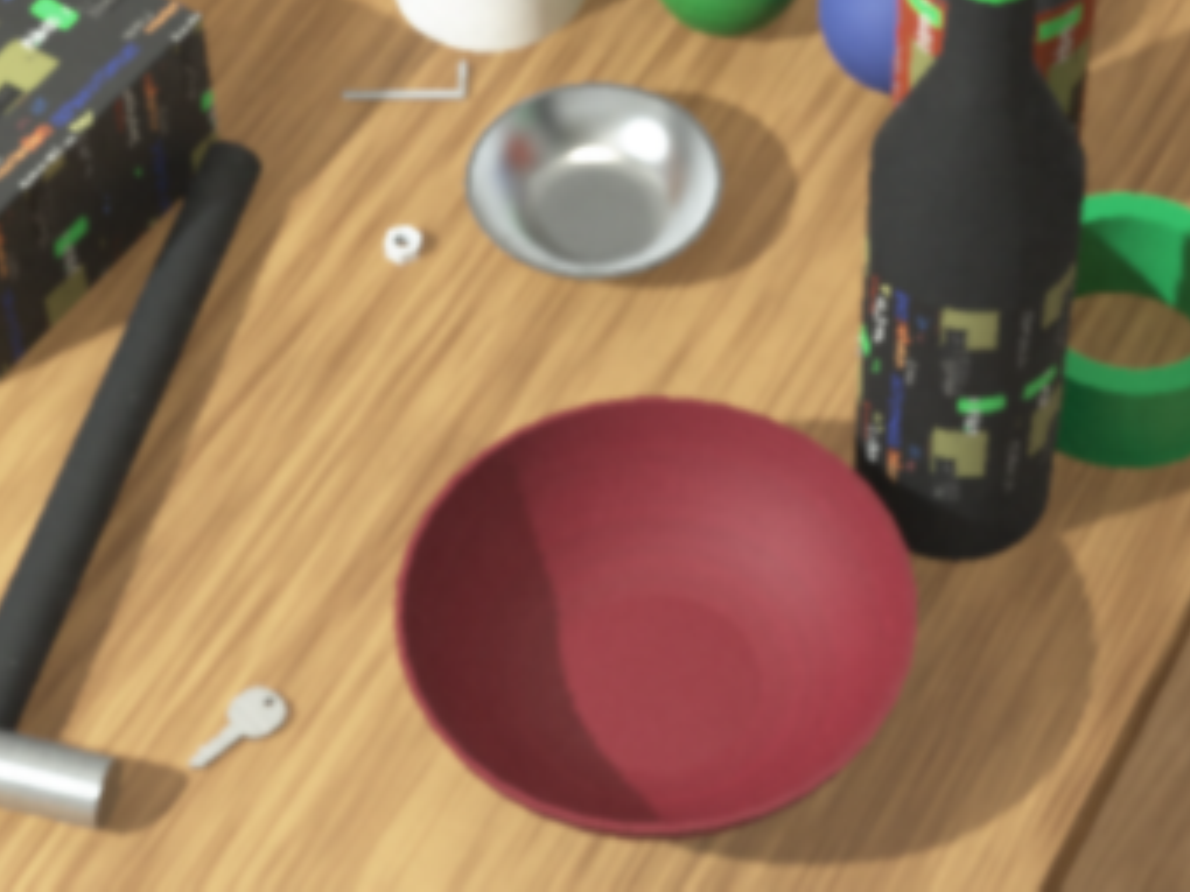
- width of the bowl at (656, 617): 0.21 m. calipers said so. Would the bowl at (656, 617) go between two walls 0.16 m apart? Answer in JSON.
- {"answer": false}
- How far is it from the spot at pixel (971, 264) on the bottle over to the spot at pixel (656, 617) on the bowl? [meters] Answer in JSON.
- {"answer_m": 0.24}
